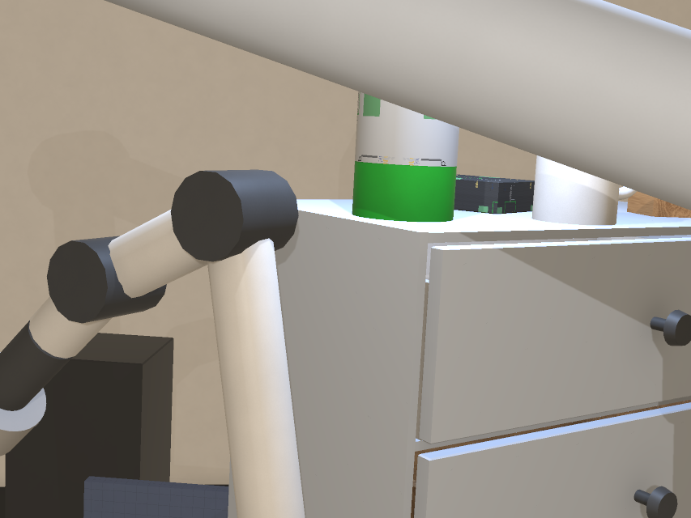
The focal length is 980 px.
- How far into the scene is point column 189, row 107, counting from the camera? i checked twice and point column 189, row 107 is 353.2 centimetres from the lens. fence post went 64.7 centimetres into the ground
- From what you told me, 353.2 centimetres.
